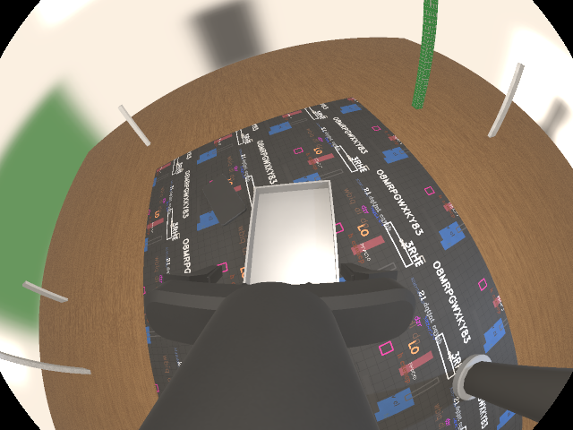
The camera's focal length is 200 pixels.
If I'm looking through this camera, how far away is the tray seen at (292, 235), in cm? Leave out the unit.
38.8

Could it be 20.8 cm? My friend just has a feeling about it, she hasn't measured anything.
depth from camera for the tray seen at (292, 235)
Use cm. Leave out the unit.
38.8

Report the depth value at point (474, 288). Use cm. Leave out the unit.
25.3

